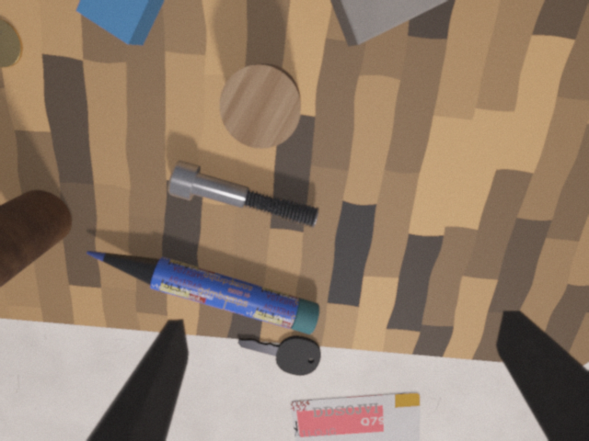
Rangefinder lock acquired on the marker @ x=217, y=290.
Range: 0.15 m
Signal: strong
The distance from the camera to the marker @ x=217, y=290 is 0.15 m.
